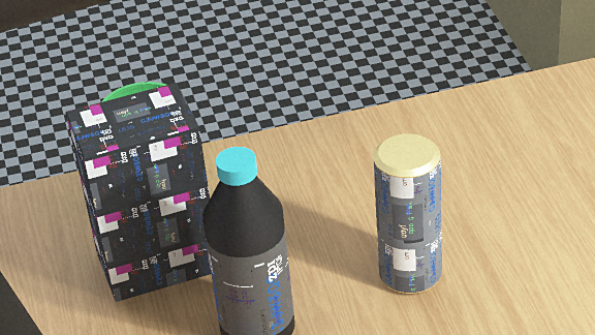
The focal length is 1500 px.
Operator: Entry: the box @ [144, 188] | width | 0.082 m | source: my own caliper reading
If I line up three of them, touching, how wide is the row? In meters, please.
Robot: 0.246 m
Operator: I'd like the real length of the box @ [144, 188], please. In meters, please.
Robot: 0.135 m
